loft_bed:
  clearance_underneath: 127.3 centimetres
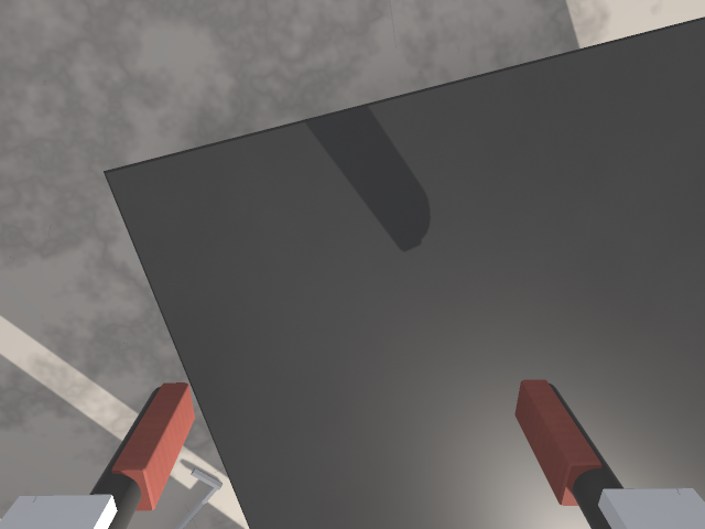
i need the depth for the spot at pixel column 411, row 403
About 16.1 centimetres.

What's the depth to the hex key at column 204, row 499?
24.6 centimetres, roughly.

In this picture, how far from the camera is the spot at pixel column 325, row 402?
That's 15.6 centimetres.

